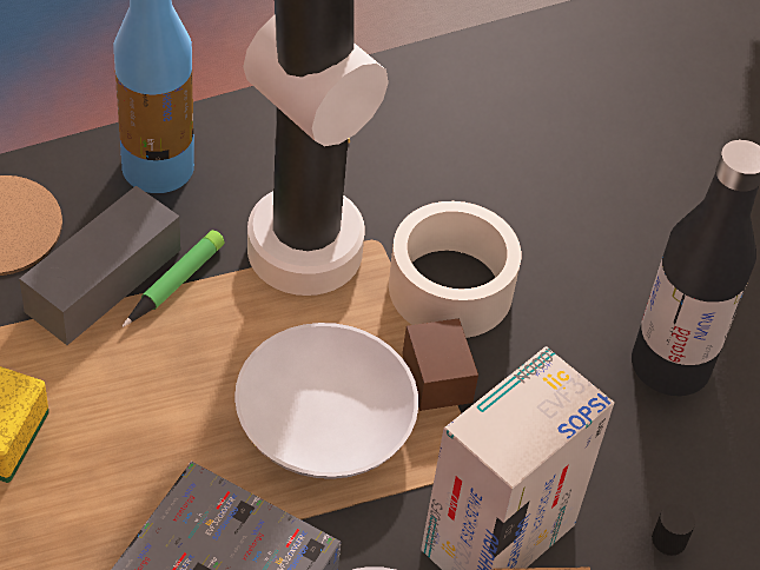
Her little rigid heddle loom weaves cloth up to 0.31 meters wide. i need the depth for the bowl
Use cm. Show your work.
Physical size: about 13.0 cm
Edges: (236, 401), (417, 401)
Size in the image = 417 - 236 = 181 px
Focal length: about 1630 px
Distance from the camera = focal length * physical size / size in the image = 1630 * 13.0 / 181 = 117.1 cm
